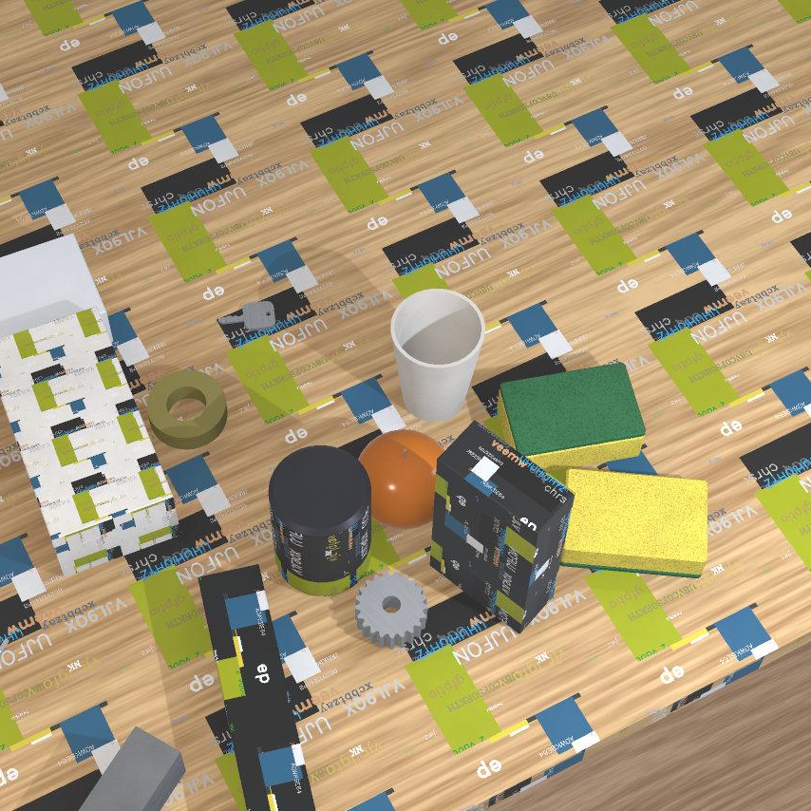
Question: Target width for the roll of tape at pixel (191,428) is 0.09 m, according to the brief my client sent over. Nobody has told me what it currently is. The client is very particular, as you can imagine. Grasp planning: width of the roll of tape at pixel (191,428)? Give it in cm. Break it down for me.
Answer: Depth ≈ 140.4 cm
Endpoints: (148, 414), (226, 404)
Size in the image = √((226 - 148)² + (414 - 404)²) = 79 px
Focal length ≈ 1760 px
True size = depth · size in the image / focal length = 140.4 · 79 / 1760 = 6.3 cm
